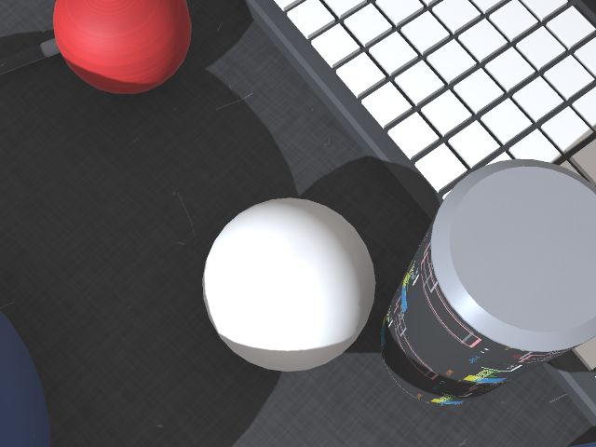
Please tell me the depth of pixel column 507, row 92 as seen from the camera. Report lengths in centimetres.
Approximately 34.8 cm.
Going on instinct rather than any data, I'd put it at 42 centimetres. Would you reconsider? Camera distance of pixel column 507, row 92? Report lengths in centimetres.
Looks like 34.8 cm.
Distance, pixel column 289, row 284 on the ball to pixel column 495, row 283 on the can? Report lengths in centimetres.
I'd say 8.8 cm.
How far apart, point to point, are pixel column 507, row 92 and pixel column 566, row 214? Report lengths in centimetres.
I'd say 16 cm.
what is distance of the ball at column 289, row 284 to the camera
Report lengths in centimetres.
Around 26.4 cm.
